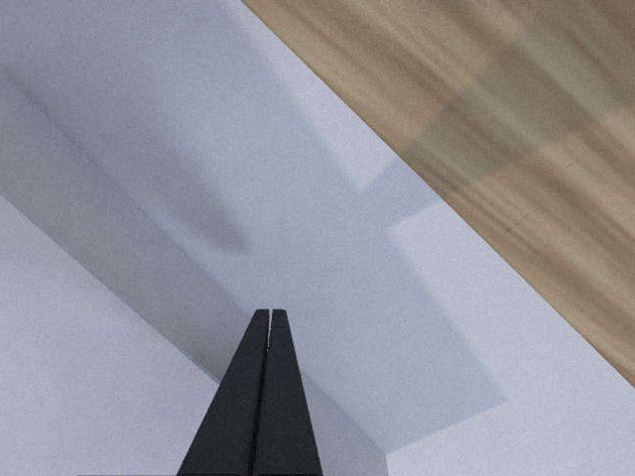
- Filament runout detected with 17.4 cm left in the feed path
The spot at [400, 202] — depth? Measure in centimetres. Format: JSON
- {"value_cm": 15.7}
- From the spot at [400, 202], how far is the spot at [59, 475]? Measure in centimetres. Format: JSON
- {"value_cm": 15.4}
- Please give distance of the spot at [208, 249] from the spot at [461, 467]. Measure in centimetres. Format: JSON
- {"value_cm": 16.4}
